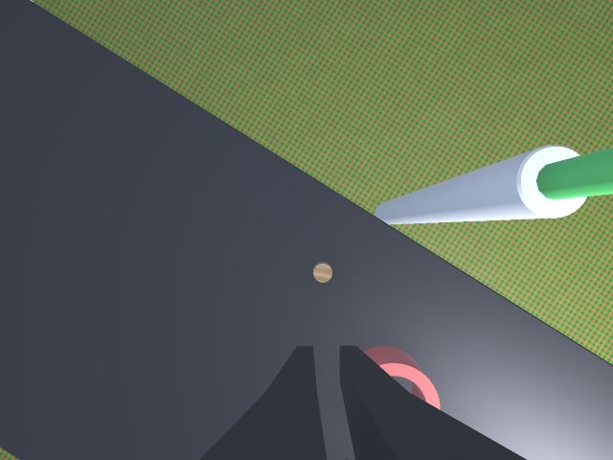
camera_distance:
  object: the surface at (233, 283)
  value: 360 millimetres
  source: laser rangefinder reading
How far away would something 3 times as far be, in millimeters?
1080
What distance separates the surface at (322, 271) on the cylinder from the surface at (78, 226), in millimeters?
315
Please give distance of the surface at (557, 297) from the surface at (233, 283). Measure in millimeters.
1289
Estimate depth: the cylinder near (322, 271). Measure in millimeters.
338
